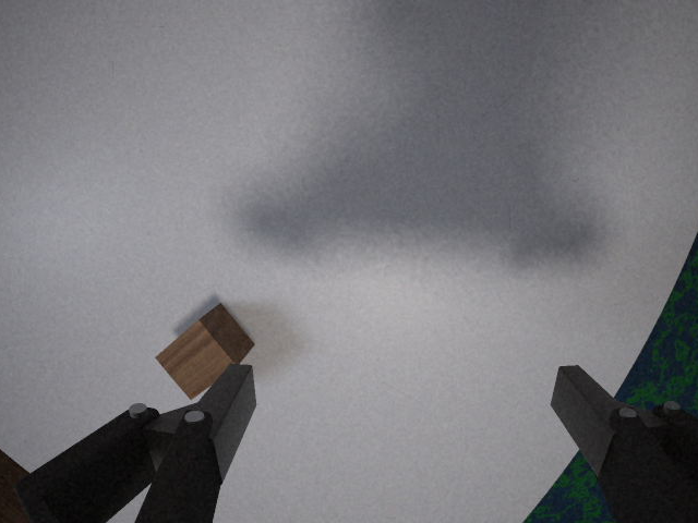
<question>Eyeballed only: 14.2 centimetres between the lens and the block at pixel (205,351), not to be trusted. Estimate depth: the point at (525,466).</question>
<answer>Roughly 22.9 centimetres from the viewpoint.</answer>
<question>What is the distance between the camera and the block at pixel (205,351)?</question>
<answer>Depth: 20.4 centimetres.</answer>
